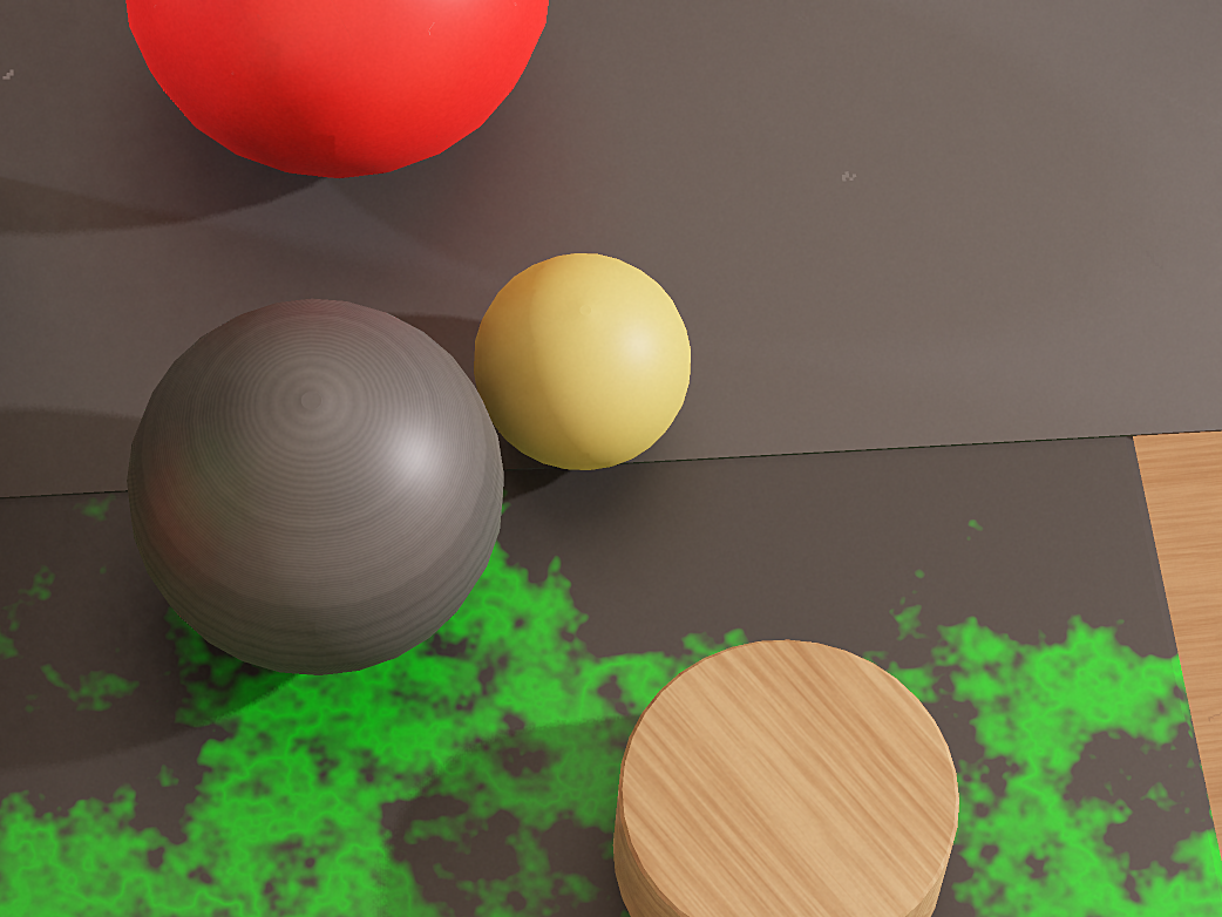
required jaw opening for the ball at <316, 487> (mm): 65
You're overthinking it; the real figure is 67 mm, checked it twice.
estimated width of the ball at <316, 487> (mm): 67
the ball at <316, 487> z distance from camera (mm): 784
